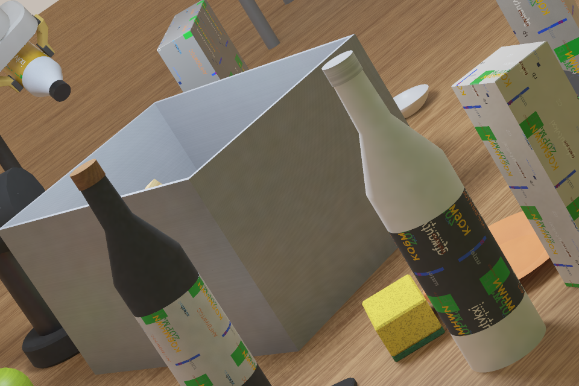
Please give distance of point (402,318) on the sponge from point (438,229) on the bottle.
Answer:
~19 centimeters.
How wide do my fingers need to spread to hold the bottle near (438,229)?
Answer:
~7 centimeters.
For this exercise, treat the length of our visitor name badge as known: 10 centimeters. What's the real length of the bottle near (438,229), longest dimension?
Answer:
~31 centimeters.
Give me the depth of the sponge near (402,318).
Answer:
~150 centimeters.
